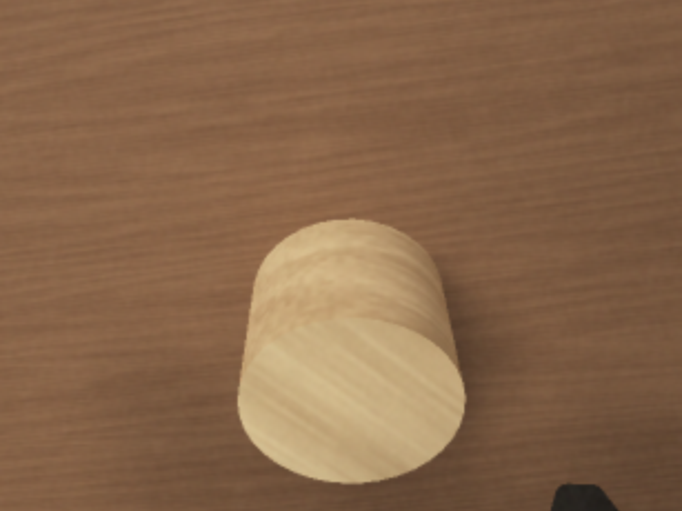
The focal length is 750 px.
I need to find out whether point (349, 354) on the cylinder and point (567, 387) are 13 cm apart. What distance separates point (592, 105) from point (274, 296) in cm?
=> 6
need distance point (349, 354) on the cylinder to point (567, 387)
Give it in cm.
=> 6.3
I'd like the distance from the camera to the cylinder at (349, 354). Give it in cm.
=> 11.5
